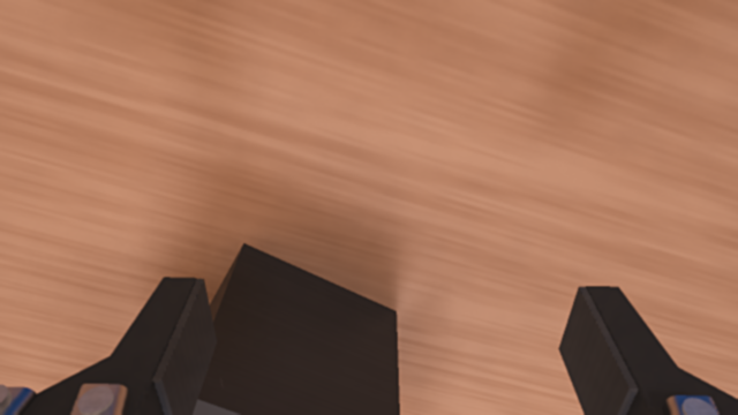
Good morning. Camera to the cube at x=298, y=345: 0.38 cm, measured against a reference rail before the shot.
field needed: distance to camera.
I think there's been a mix-up: it looks like 14 cm, not 0.38 cm.
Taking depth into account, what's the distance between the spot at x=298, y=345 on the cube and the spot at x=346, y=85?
7.1 cm
